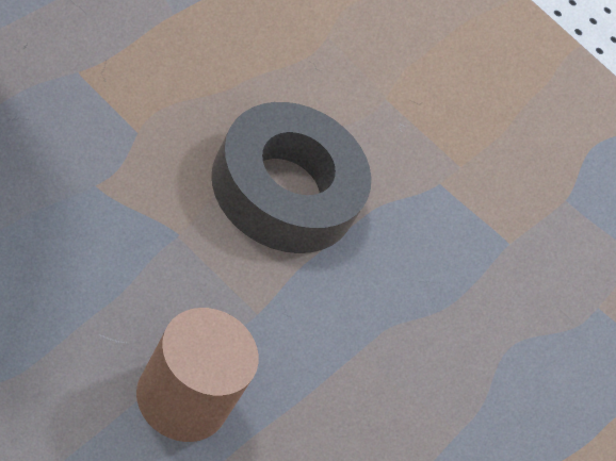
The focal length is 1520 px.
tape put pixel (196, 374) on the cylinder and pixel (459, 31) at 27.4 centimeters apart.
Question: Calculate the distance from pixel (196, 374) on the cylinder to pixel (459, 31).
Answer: 27.4 centimeters.

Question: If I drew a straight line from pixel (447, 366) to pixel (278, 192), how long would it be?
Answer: 9.8 centimeters.

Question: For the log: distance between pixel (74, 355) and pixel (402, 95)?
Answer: 21.6 centimeters.

